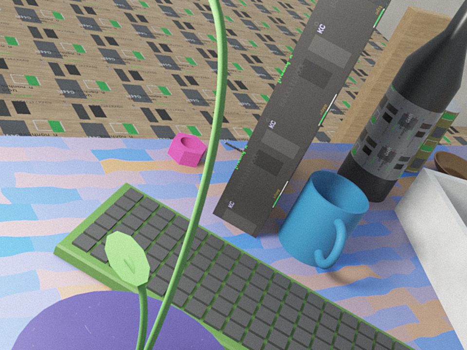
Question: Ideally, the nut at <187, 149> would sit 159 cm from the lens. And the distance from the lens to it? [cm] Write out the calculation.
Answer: Real span ≈ 3.9 cm
Endpoints: (171, 142), (201, 156)
Span in the image = √((201 − 171)² + (156 − 142)²) = 33 px
Focal length ≈ 630 px
Depth = focal length × real span / span in the image = 630 × 3.9 / 33 = 74.5 cm
